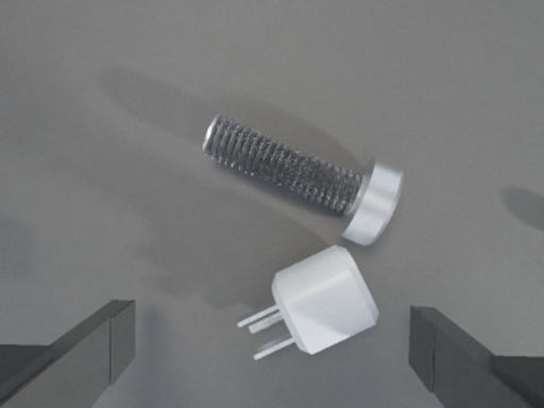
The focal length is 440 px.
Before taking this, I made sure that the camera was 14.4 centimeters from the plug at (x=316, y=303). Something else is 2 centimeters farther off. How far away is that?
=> It works out to 16.4 centimeters.
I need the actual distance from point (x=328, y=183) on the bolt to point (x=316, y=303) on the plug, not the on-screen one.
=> Straight line: 4 centimeters.
